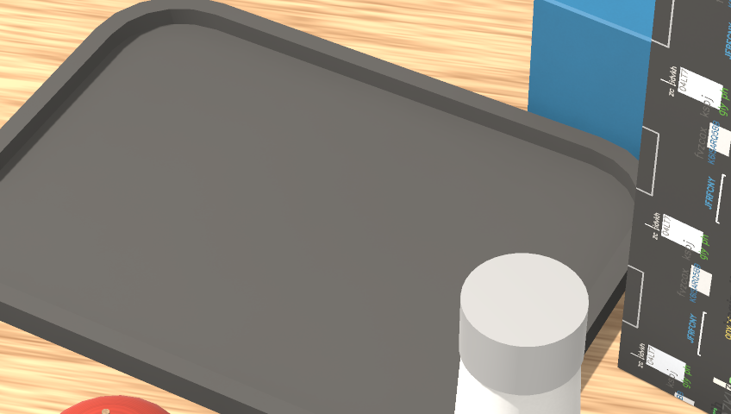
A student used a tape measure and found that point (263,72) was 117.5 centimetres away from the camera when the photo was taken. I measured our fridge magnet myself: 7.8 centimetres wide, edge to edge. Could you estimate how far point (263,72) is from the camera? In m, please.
The distance from the camera to point (263,72) is 1.175 m.

